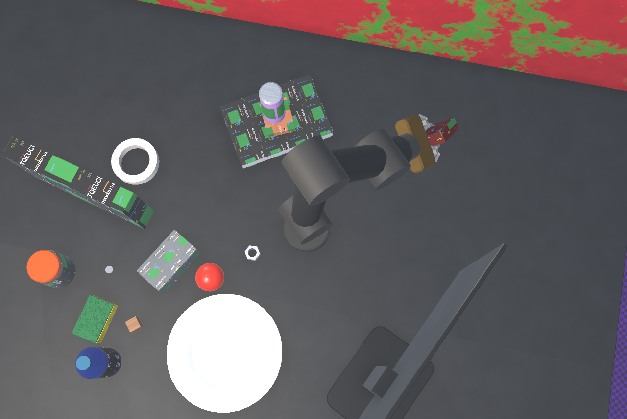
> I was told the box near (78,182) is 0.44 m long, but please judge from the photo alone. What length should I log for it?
about 0.35 m
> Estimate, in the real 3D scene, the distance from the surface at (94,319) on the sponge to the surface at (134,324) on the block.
about 0.09 m
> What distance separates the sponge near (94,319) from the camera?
about 1.56 m
